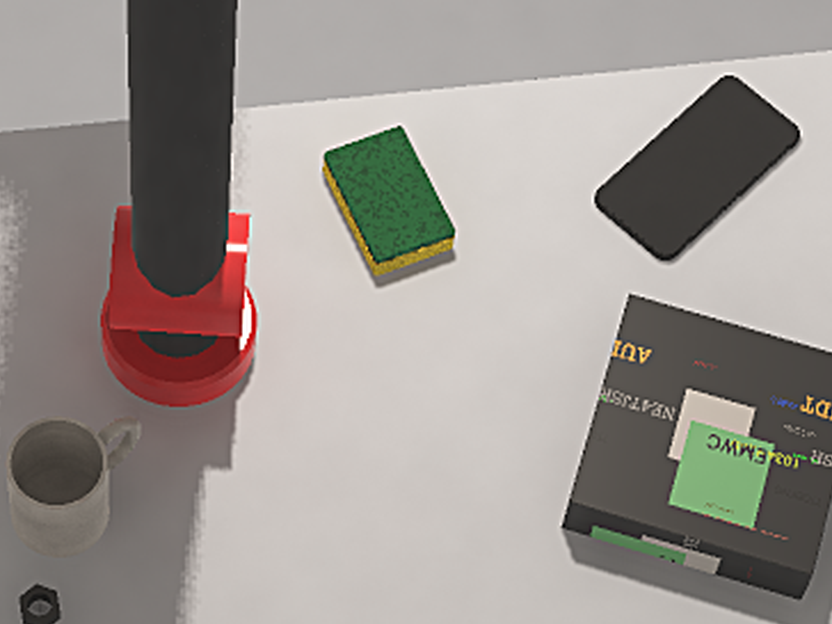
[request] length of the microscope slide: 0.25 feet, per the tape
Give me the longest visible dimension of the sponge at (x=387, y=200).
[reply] Around 0.3 feet, longest side.
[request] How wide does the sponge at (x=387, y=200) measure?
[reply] Around 0.2 feet, I'd say.
